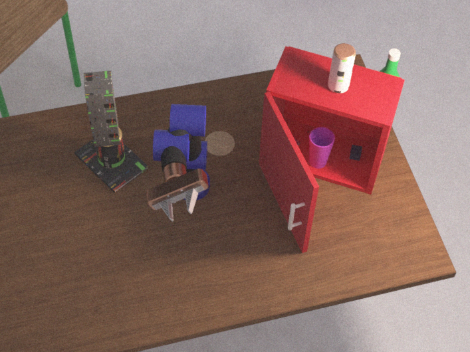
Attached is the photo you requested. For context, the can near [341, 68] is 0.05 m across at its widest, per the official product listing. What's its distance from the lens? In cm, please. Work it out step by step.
Actual size = 5.0 cm (your figure)
Edges: (331, 66), (351, 70)
Apparent size = √((351 − 331)² + (70 − 66)²) = 20 px
Focal length ≈ 880 px
Depth = focal length × actual size / apparent size = 880 × 5.0 / 20 = 220.0 cm
